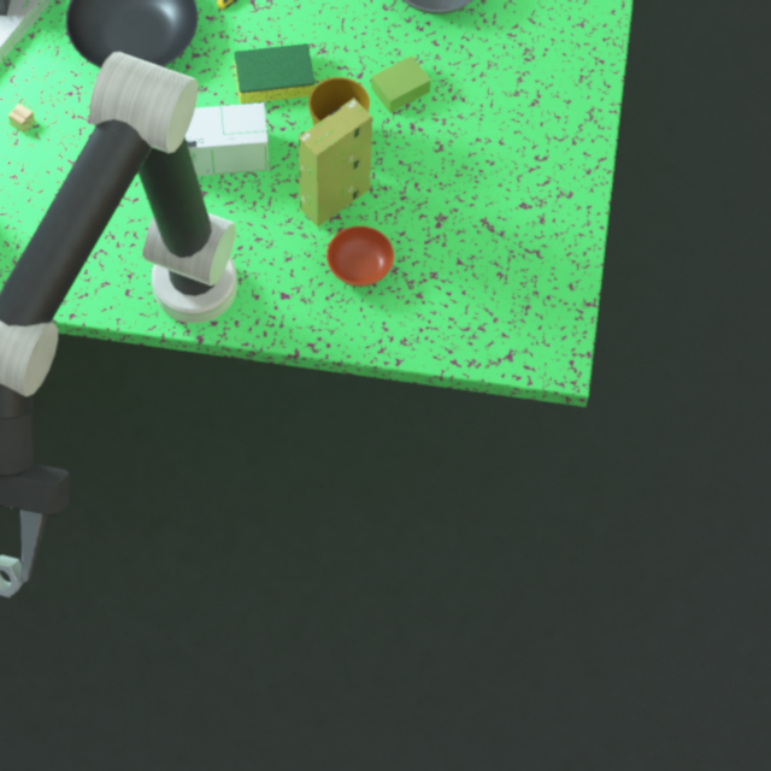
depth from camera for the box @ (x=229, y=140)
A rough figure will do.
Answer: 271cm.
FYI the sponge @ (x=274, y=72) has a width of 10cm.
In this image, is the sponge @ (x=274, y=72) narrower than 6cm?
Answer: No.
